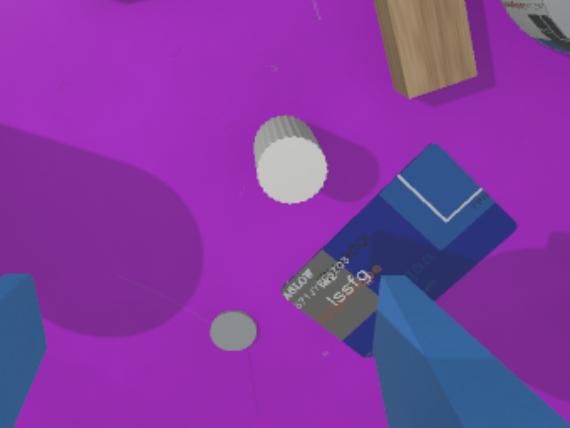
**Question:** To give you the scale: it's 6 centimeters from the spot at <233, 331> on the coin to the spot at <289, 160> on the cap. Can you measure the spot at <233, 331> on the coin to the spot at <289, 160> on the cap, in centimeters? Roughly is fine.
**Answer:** 6 centimeters

